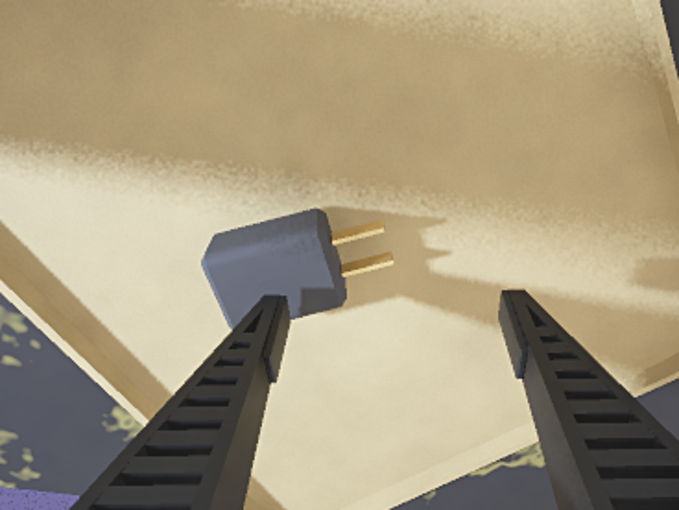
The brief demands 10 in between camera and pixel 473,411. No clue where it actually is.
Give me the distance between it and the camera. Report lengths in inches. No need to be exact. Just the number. 9
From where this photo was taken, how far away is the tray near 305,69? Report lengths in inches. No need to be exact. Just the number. 6
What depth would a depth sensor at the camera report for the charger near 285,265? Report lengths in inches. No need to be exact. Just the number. 6
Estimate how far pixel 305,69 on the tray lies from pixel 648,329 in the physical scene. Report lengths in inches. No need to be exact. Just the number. 7
